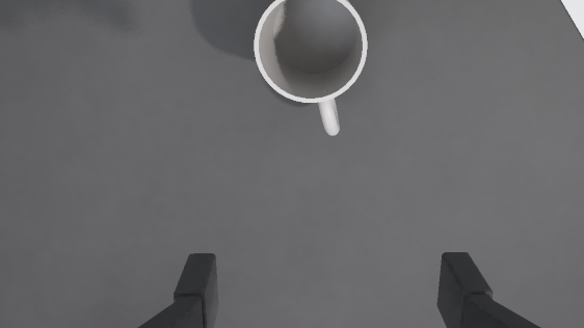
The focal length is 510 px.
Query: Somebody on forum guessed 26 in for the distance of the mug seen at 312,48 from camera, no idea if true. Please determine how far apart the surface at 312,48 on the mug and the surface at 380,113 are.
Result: 3.3 in.
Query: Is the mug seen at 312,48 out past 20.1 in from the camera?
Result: No.
